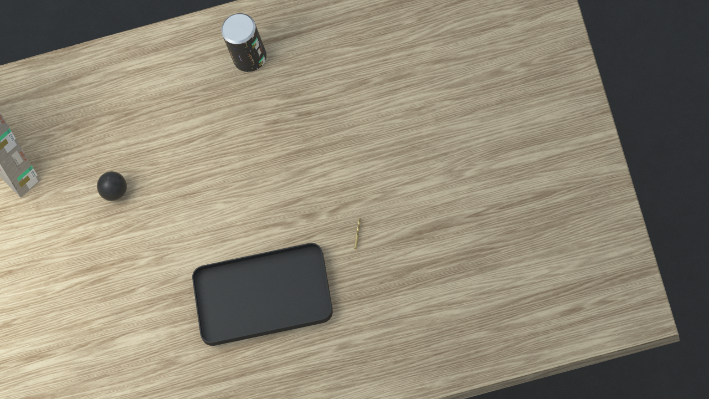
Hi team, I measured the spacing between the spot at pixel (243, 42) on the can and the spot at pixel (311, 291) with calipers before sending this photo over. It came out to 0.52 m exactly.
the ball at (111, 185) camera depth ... 5.44 m
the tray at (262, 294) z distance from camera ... 5.35 m
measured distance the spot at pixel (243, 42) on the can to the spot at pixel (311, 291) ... 0.52 m
